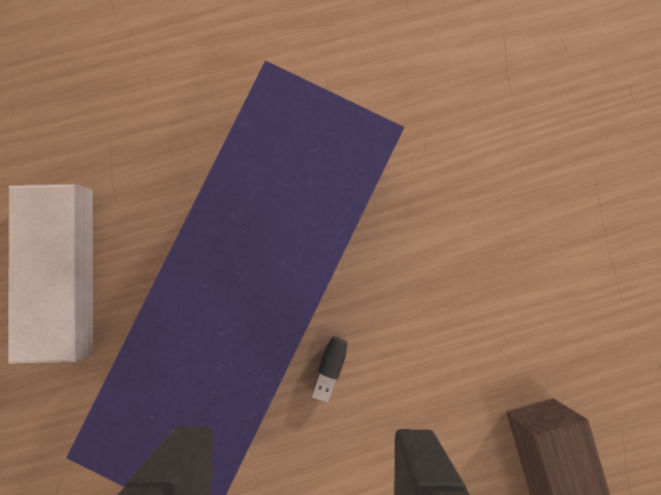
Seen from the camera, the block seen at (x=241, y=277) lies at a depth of 14 cm.
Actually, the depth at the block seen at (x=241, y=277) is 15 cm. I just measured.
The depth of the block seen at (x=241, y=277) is 15 cm.
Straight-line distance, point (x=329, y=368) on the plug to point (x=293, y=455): 5 cm.
